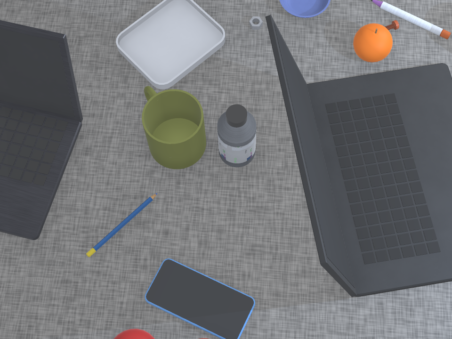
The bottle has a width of 55 millimetres.
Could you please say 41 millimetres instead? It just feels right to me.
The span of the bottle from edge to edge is 55 millimetres.
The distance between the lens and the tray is 1218 millimetres.
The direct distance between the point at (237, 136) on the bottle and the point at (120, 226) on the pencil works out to 220 millimetres.
